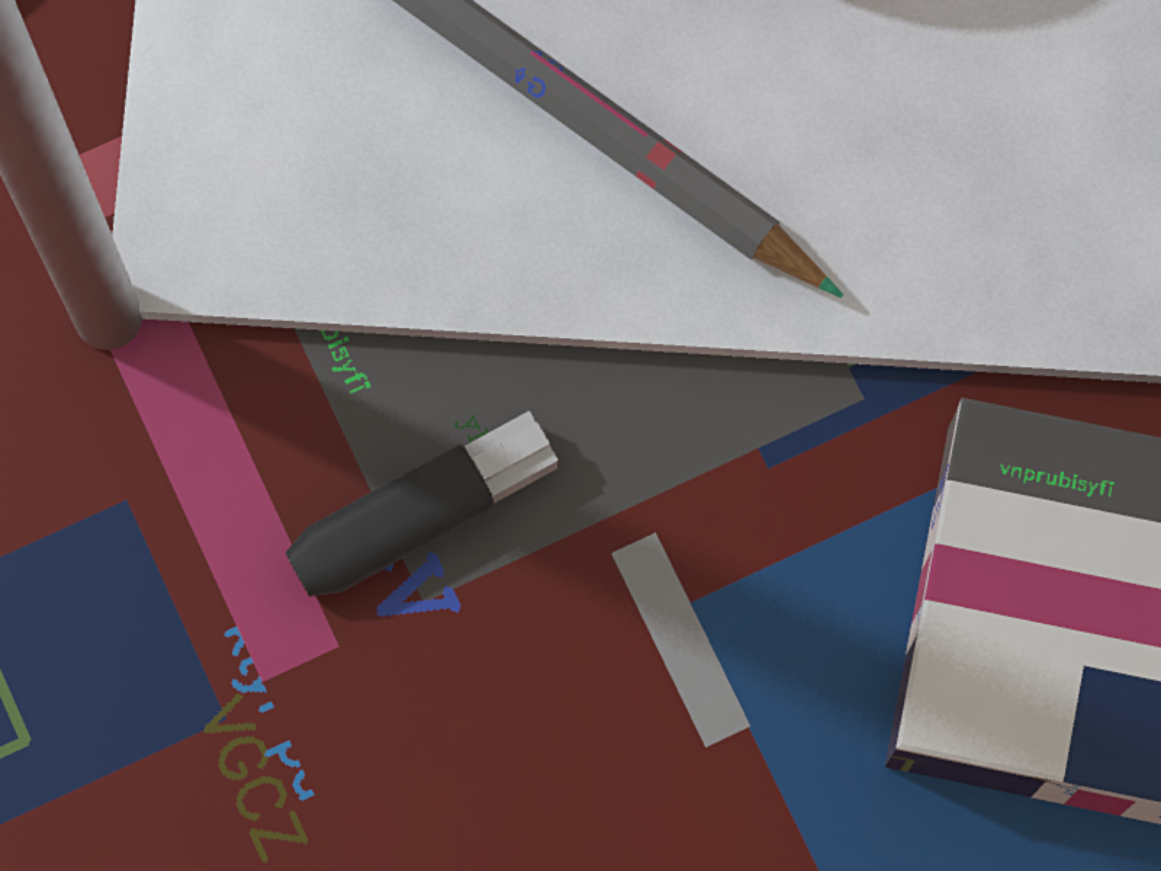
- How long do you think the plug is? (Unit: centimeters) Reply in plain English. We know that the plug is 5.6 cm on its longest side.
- 5.6 cm end to end.
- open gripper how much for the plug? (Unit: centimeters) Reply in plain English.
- 1.4 cm
